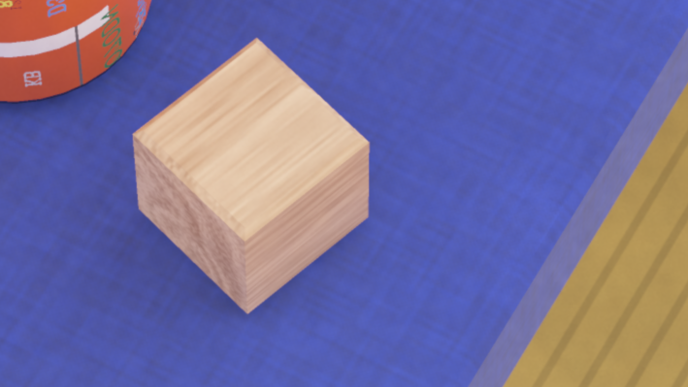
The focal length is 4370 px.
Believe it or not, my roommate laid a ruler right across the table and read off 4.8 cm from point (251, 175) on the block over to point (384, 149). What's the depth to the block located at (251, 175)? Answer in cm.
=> 83.5 cm
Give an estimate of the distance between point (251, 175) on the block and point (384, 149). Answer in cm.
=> 4.8 cm
